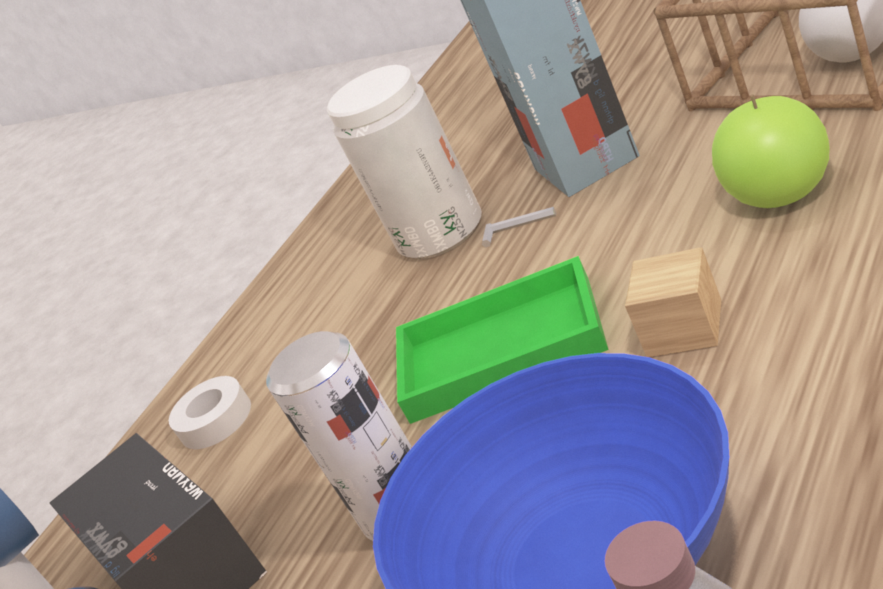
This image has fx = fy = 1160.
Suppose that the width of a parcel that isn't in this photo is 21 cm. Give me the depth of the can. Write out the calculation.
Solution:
Physical size: about 5.2 cm
Edges: (312, 455), (387, 405)
Apparent size = sqrt((387 - 312)^2 + (455 - 405)^2) = 90 px
Distance = focal length * physical size / apparent size = 1160 * 5.2 / 90 = 67.0 cm
